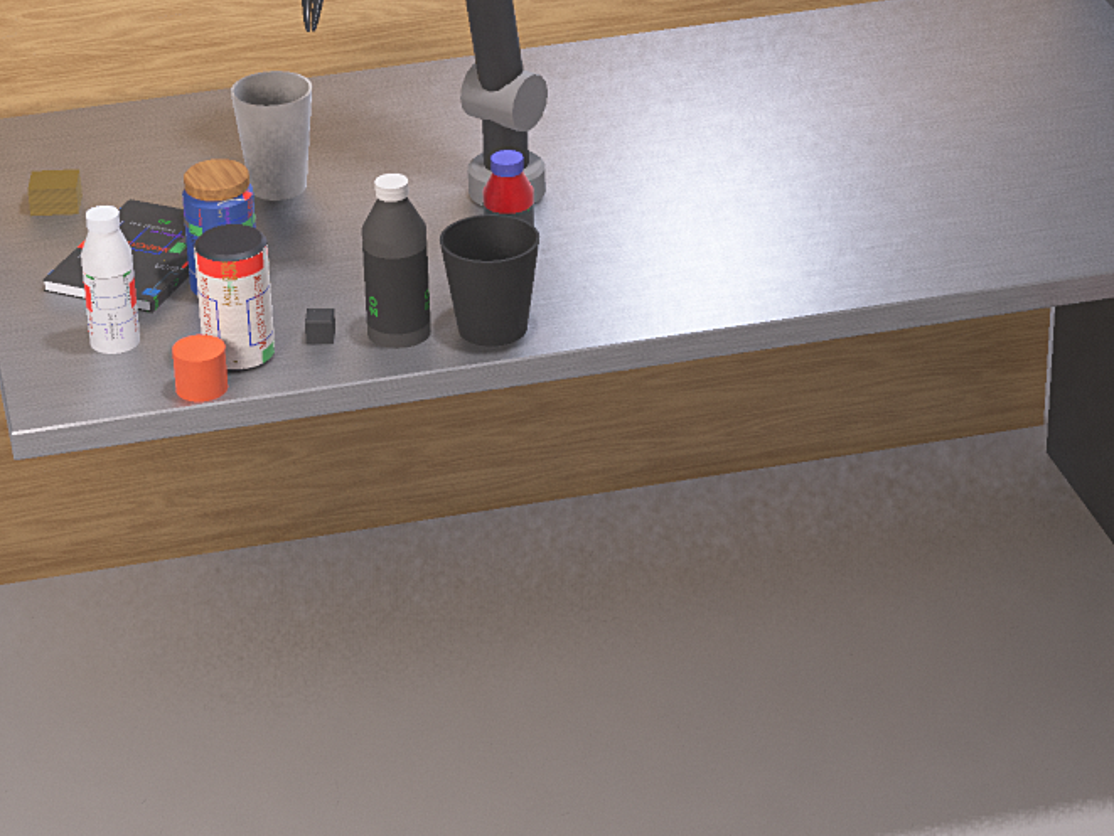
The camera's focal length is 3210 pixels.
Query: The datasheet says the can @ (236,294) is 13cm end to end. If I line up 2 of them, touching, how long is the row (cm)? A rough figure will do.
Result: 26cm
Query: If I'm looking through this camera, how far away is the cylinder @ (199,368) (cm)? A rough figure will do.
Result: 278cm
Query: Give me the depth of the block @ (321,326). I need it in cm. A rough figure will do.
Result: 286cm
